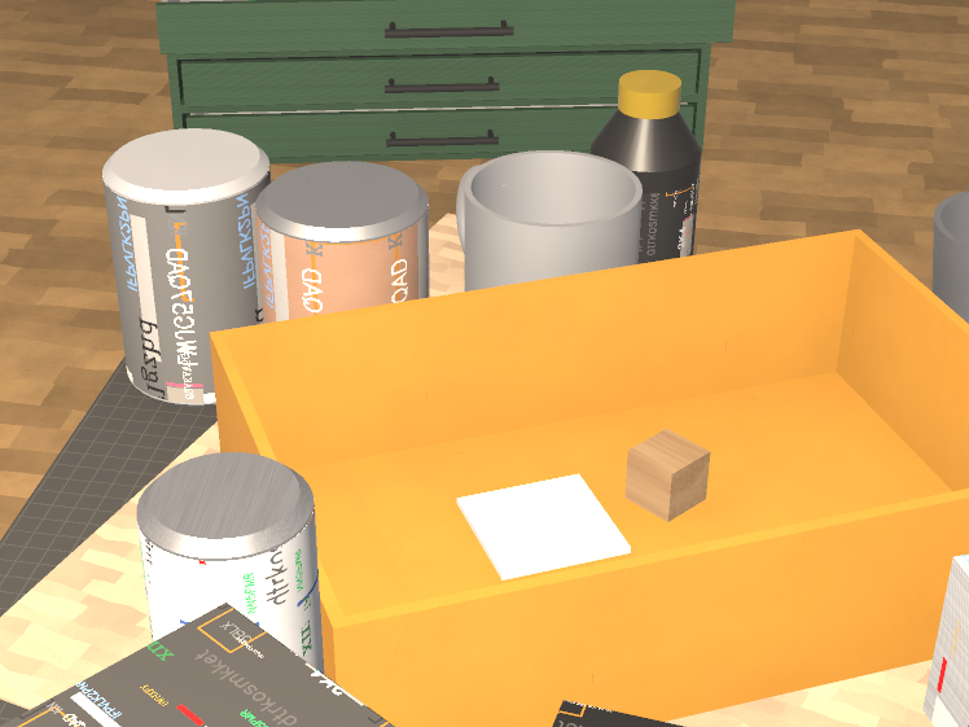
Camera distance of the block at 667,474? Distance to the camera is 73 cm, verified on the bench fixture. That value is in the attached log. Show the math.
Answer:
Depth ~ 73.0 cm (your figure)
No estimate is needed, so the answer is 73.0 cm.
